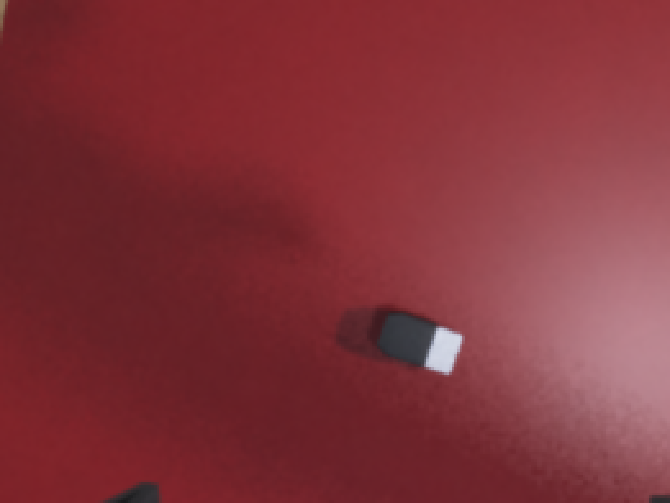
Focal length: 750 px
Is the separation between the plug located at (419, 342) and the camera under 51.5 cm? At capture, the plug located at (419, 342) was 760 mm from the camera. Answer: no
